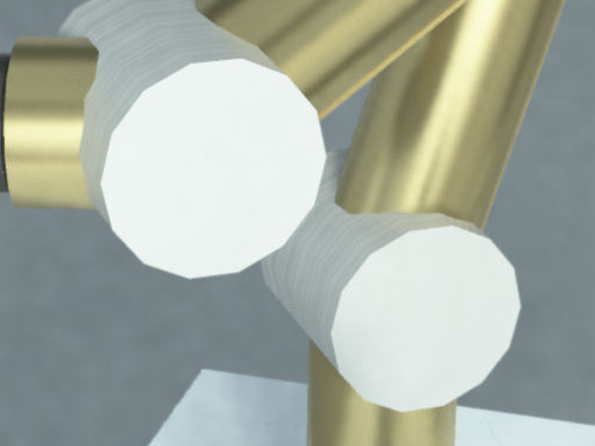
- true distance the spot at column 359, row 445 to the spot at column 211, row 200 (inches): 9.9
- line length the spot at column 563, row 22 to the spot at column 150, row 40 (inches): 159.5
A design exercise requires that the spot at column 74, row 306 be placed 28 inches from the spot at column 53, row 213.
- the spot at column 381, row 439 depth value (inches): 51
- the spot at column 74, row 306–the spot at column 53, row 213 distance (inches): 14
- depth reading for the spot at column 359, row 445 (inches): 51.1
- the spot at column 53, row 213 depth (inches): 164.9
